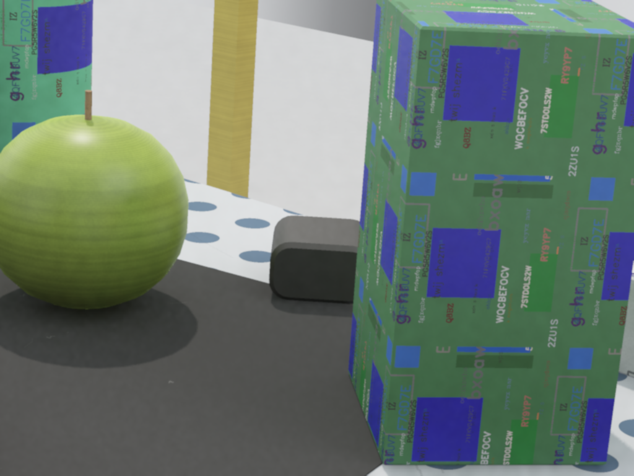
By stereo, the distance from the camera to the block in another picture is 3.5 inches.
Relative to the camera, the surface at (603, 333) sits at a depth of 16.7 inches.
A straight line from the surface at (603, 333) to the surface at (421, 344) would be 2.1 inches long.
